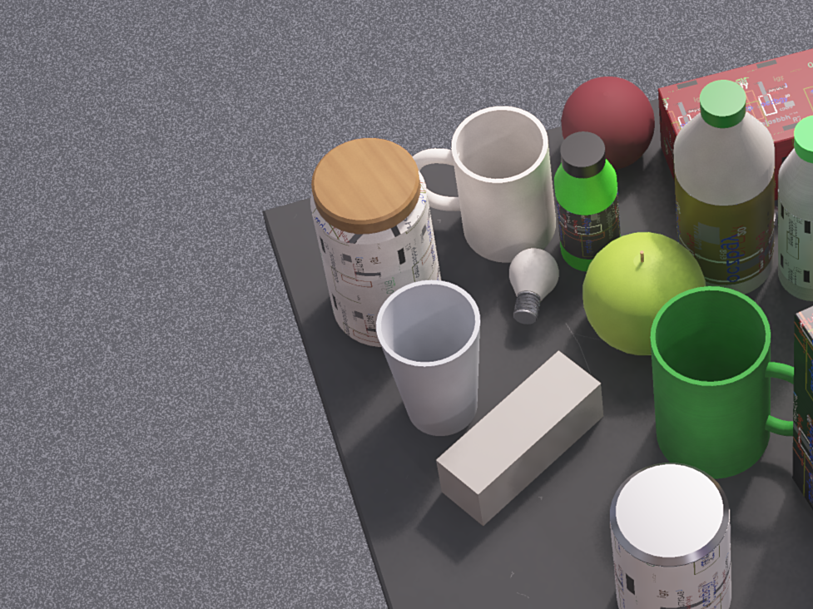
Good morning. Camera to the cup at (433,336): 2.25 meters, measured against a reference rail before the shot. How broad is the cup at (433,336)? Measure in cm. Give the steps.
Distance ≈ 225.0 cm (given)
Endpoints: (386, 358), (478, 358)
Apparent size = 478 - 386 = 92 px
Focal length ≈ 2900 px
Real size = distance · apparent size / focal length = 225.0 · 92 / 2900 = 7.1 cm
